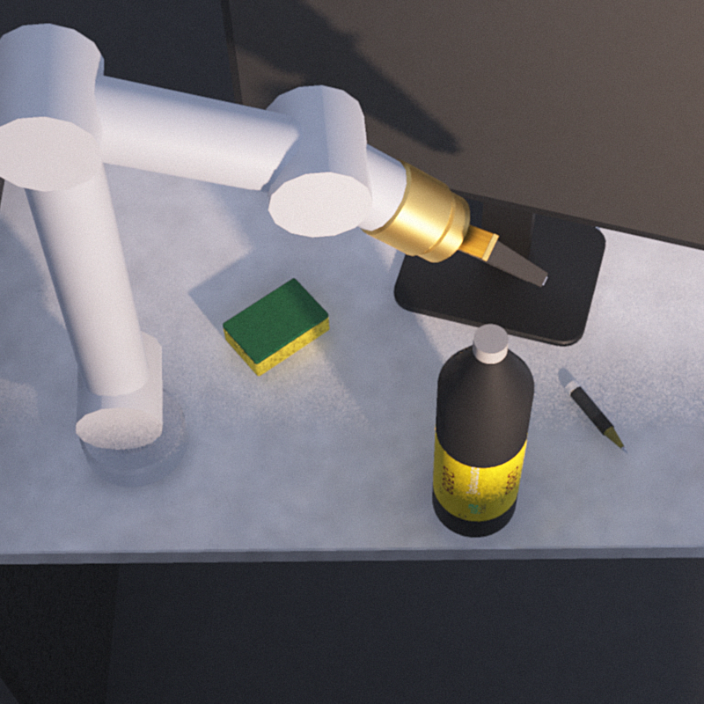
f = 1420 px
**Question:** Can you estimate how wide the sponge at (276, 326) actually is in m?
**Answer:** 0.07 meters.

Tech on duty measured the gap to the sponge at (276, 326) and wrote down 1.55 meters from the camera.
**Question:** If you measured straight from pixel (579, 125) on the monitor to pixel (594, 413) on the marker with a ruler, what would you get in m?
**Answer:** 0.31 meters.

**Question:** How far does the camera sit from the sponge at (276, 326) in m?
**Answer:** 1.55 meters.

